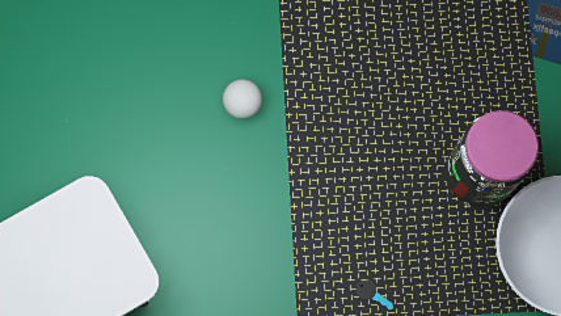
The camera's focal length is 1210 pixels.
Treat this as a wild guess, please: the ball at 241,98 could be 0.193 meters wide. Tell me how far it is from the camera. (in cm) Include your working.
Actual span ~ 4.1 cm
Endpoints: (229, 85), (255, 112)
Apparent span = sqrt((255 - 229)**2 + (112 - 85)**2) = 37 px
Distance = focal length * actual span / apparent span = 1210 * 4.1 / 37 = 134.1 cm
